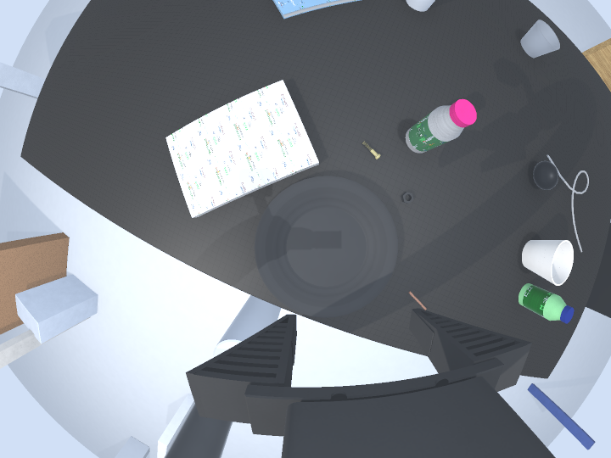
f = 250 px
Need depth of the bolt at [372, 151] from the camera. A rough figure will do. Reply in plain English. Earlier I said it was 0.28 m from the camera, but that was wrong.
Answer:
The depth at the bolt at [372, 151] is 0.35 m.
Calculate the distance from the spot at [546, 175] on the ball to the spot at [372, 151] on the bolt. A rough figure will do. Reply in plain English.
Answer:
The distance from the spot at [546, 175] on the ball to the spot at [372, 151] on the bolt is 0.34 m.
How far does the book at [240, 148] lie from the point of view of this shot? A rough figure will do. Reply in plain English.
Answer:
The depth at the book at [240, 148] is 0.34 m.
